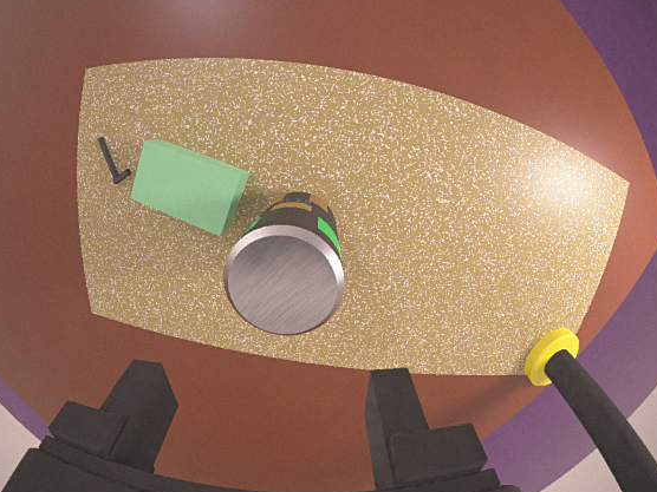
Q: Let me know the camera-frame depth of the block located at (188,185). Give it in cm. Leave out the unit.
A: 22.5
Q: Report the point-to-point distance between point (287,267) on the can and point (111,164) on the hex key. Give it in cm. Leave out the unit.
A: 23.3
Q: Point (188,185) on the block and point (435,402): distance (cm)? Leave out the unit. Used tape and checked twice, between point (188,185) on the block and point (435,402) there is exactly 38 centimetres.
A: 38
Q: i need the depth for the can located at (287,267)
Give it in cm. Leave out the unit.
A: 14.9
